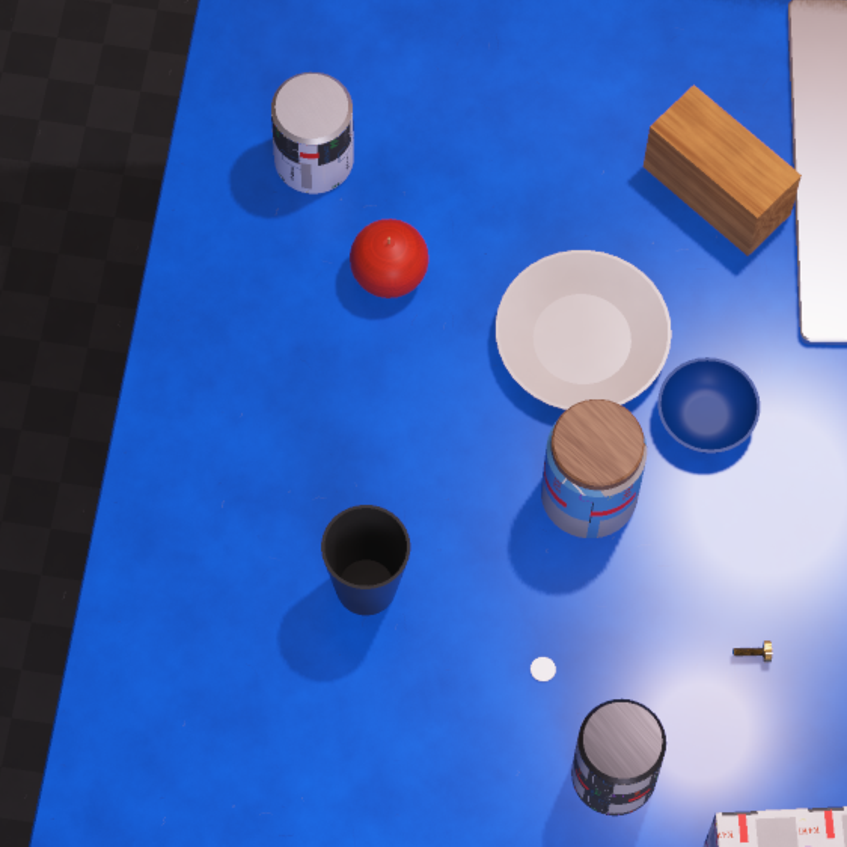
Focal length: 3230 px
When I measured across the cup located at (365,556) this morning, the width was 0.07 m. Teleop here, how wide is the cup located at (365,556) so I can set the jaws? 0.07 m
